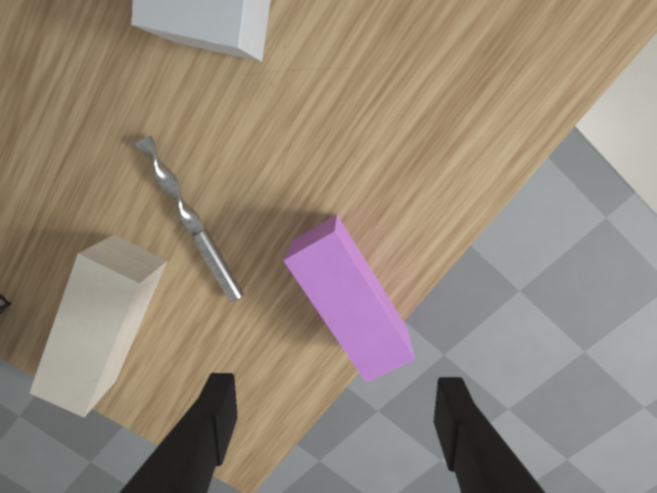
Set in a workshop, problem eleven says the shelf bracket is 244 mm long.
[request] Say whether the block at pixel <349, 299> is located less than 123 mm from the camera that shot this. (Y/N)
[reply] N
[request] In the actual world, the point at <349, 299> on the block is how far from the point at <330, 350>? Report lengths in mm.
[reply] 62 mm
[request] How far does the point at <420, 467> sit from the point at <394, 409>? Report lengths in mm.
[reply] 51 mm
